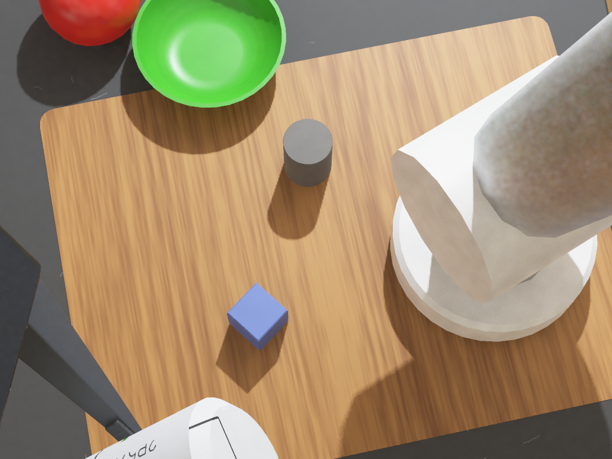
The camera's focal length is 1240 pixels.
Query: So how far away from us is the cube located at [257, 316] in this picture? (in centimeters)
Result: It's 82 cm away.
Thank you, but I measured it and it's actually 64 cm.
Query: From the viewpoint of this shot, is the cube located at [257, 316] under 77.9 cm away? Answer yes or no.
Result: yes
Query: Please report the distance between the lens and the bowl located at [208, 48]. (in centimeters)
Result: 70.9 cm.
